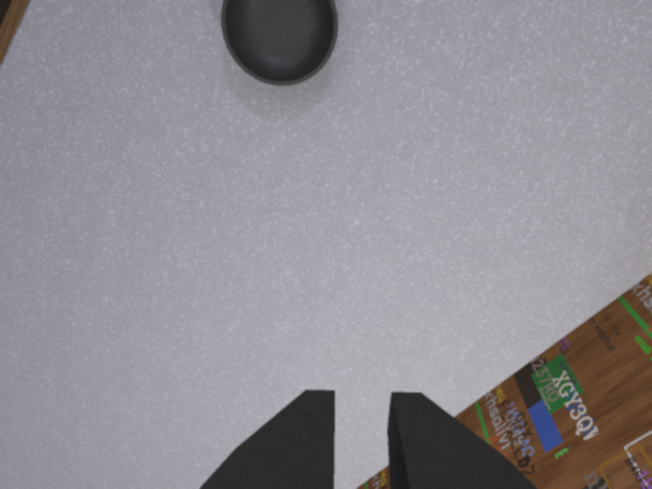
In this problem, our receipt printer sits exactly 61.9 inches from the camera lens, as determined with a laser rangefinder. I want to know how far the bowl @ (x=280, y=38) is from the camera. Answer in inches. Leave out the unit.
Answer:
14
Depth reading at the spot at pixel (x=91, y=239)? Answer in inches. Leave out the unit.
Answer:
17.6
